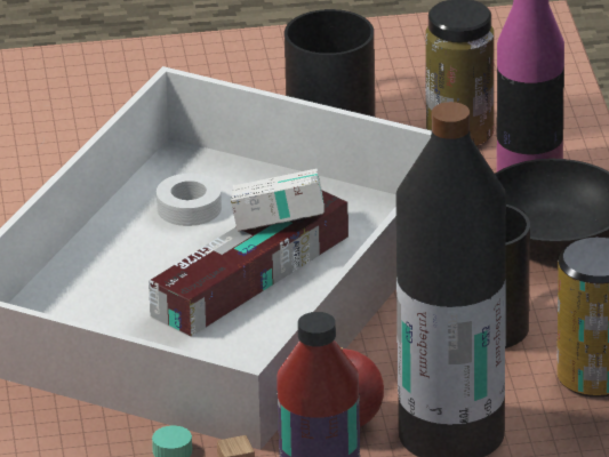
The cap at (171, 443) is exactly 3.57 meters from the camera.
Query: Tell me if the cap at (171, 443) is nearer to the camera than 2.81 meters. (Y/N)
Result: N
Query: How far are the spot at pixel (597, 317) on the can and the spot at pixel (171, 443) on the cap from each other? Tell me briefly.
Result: Straight line: 0.38 meters.
